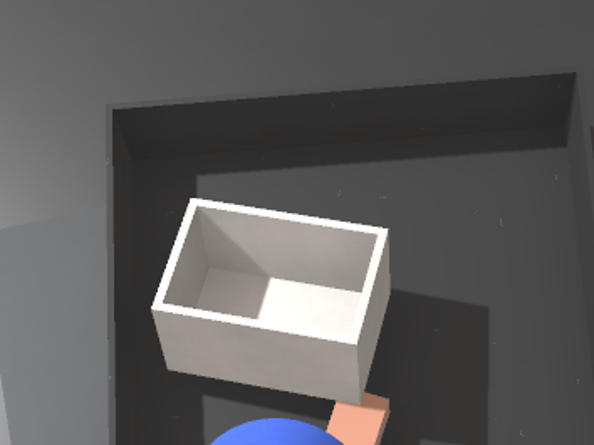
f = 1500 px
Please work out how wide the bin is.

5.3 inches

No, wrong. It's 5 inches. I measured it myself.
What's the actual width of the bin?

5 inches

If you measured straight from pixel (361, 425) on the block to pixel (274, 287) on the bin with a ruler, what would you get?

4.2 inches

